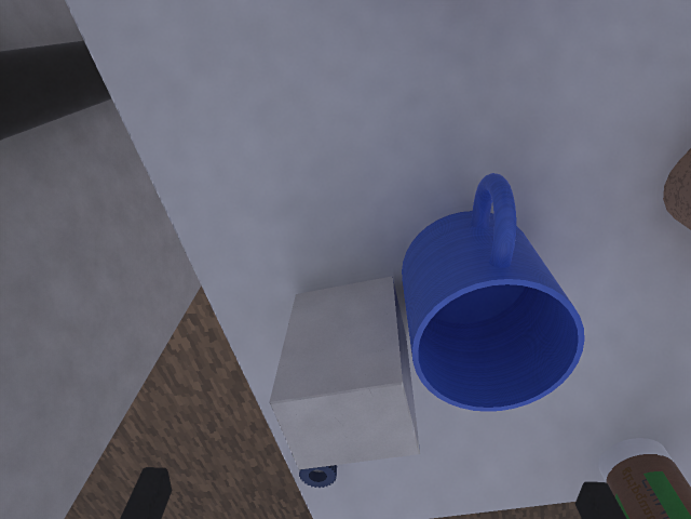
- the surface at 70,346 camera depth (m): 0.62
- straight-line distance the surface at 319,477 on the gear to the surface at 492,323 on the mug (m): 0.21
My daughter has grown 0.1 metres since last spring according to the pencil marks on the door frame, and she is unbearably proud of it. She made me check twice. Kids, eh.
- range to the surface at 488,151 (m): 0.27
